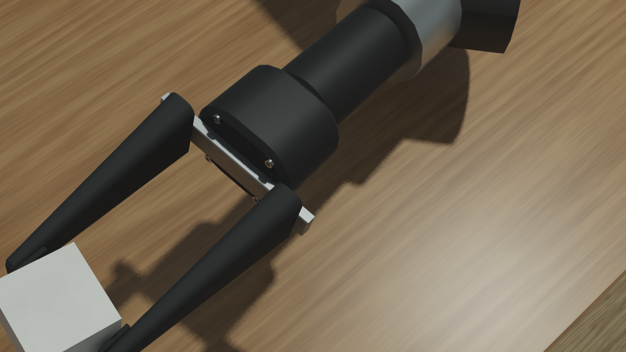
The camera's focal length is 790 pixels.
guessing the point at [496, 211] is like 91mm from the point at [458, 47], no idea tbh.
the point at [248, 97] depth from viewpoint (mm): 385
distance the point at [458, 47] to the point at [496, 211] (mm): 109
